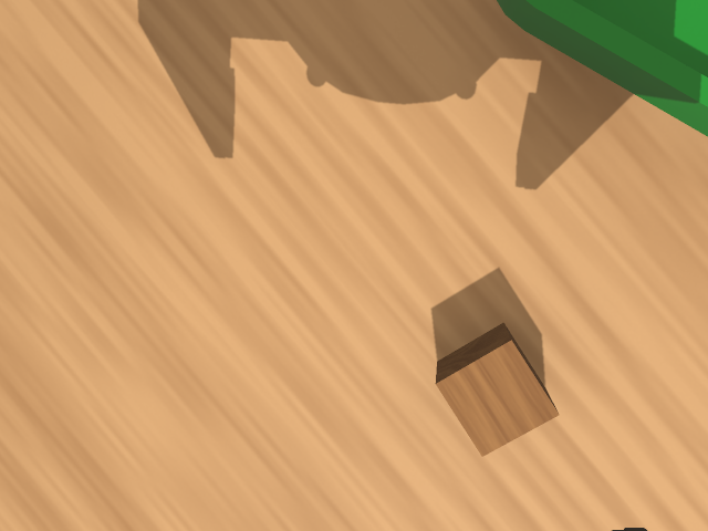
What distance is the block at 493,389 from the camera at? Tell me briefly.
14.2 cm or so.
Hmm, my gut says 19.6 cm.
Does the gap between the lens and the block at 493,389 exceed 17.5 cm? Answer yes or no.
No
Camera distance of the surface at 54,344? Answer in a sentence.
It's about 18 cm away.
